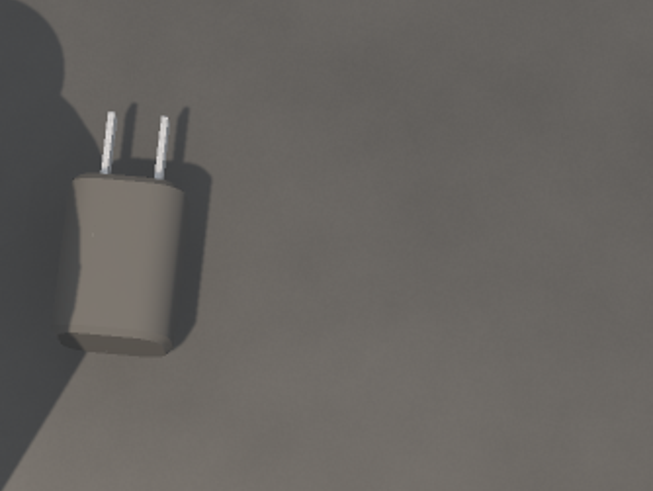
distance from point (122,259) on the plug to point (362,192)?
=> 6.6 centimetres.
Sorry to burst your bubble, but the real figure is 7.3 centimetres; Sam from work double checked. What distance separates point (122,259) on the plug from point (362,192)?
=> 7.3 centimetres.
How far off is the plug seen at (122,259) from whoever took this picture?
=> 58.2 centimetres.
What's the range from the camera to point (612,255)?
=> 61.1 centimetres.
